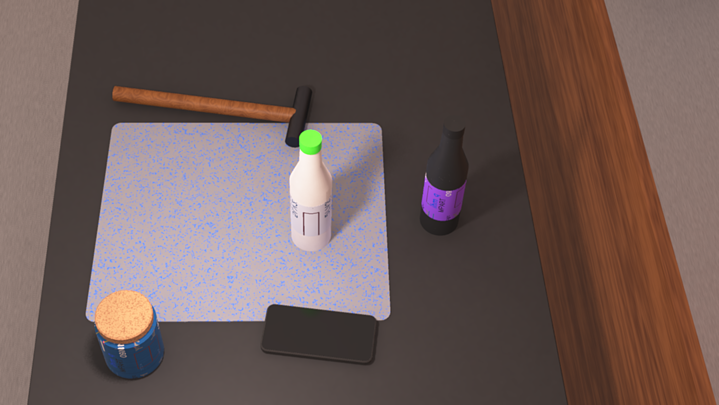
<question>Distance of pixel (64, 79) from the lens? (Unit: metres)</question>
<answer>2.77 meters</answer>
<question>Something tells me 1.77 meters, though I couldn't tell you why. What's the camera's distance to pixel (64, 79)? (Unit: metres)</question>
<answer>2.77 meters</answer>
